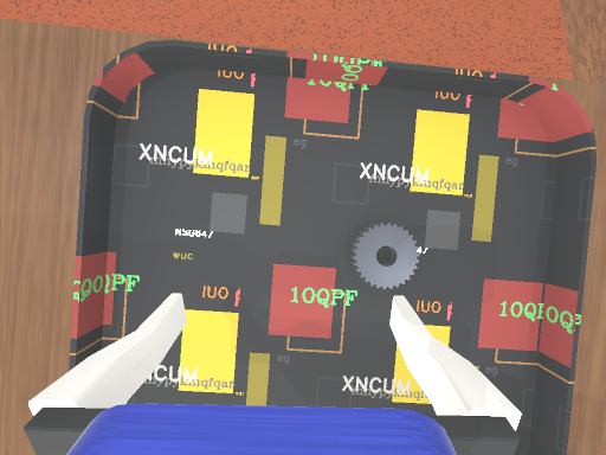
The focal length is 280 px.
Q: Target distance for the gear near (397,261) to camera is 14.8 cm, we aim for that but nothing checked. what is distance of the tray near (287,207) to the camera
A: About 16.1 cm.
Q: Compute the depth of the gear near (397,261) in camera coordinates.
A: It's about 15.6 cm away.
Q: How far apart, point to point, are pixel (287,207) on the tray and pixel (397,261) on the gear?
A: roughly 6.9 cm
